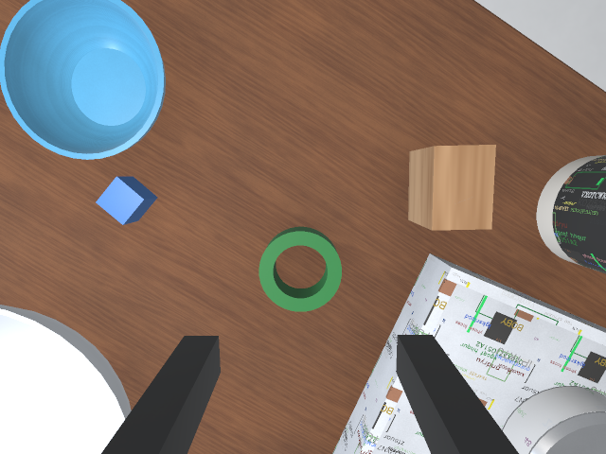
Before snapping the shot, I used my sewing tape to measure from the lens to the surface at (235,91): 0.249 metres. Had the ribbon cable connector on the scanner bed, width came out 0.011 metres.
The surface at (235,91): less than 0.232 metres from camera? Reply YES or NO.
NO
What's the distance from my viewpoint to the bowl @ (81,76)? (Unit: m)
0.244
